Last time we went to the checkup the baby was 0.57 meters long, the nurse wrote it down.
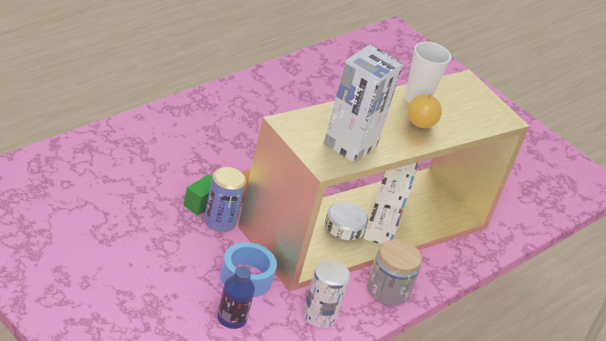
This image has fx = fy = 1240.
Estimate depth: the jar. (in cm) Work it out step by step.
Actual span ≈ 8.8 cm
Edge pixels: (373, 264), (416, 280)
Span in the image = √((416 − 373)² + (280 − 264)²) = 46 px
Depth = focal length × actual span ÷ span in the image = 1240 × 8.8 ÷ 46 = 237.2 cm
